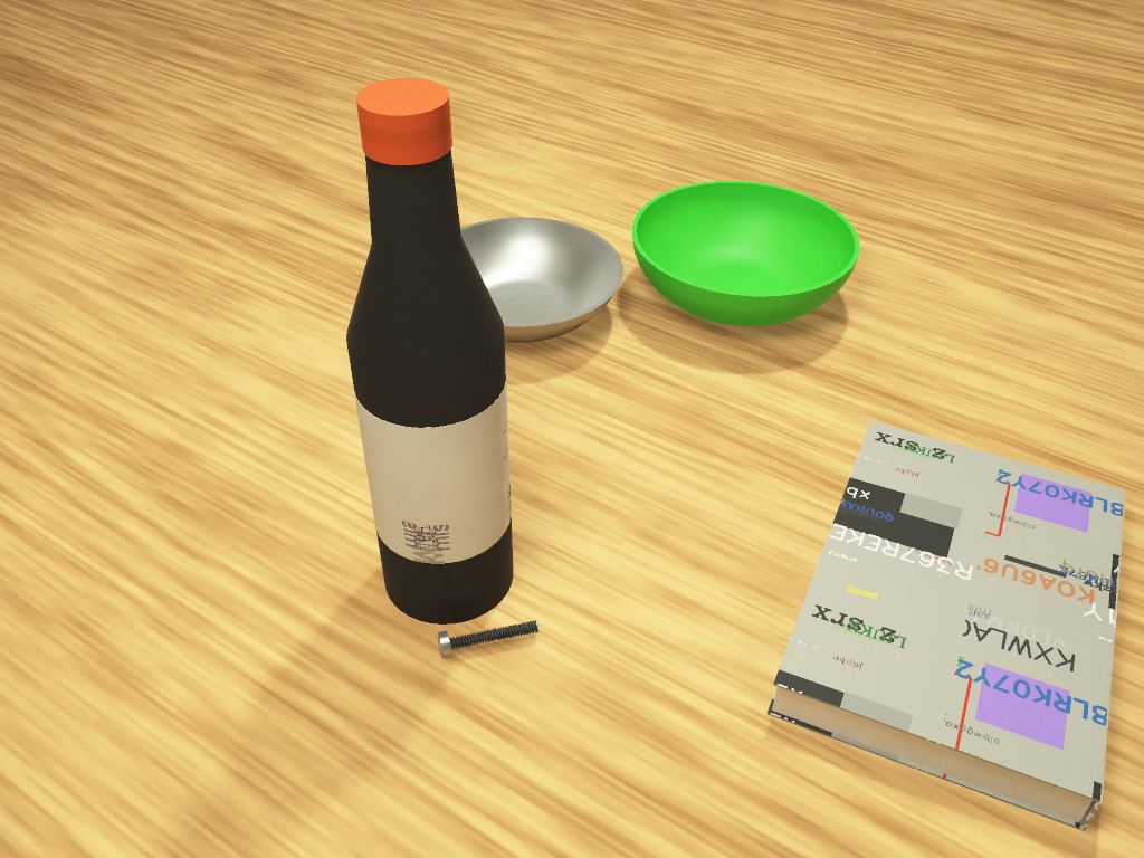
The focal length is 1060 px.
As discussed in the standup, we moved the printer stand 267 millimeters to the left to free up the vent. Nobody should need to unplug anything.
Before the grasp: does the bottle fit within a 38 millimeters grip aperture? No
